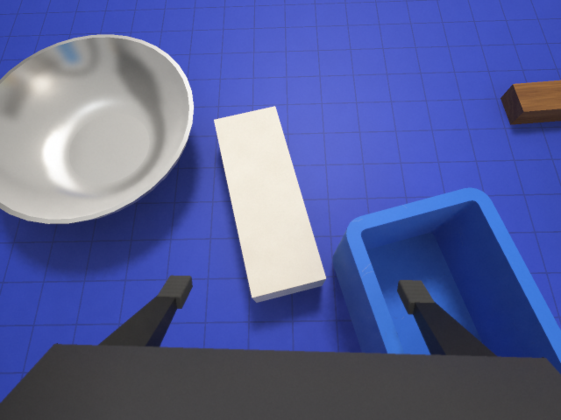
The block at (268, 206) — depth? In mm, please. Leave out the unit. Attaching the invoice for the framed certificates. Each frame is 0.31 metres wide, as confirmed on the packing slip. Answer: 225
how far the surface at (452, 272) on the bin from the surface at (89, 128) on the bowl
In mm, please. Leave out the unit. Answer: 297
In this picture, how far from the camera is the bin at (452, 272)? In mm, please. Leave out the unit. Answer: 230
